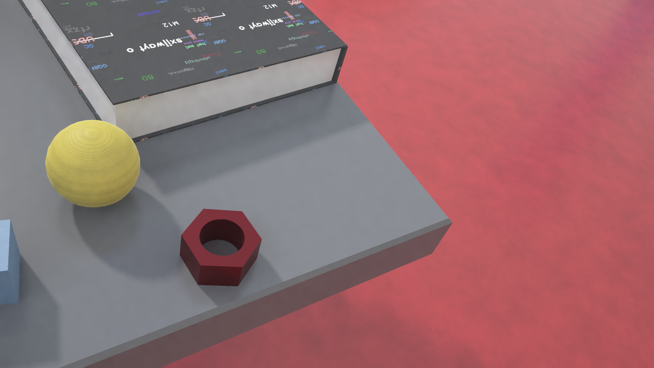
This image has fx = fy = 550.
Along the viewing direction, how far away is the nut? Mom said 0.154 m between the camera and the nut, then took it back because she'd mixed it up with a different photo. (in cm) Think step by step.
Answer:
Physical size ≈ 2.9 cm
Endpoints: (180, 245), (258, 250)
Apparent size = sqrt((258 - 180)^2 + (250 - 245)^2) = 78 px
Depth = focal length * physical size / apparent size = 550 * 2.9 / 78 = 20.4 cm
